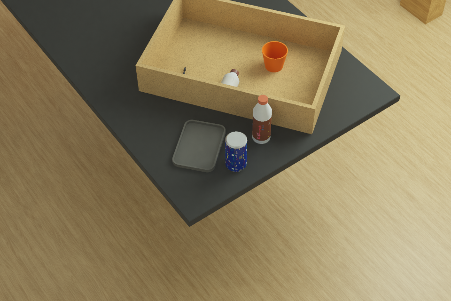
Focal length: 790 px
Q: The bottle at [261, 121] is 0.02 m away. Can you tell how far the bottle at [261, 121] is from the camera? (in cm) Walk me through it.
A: 0.02 m can't be right, so I'll go by the picture.
Real size ≈ 5.6 cm
Opposite edges: (253, 118), (271, 119)
Size in the image = √((271 - 253)² + (119 - 118)²) = 18 px
Depth = focal length × real size / size in the image = 790 × 5.6 / 18 = 245.8 cm
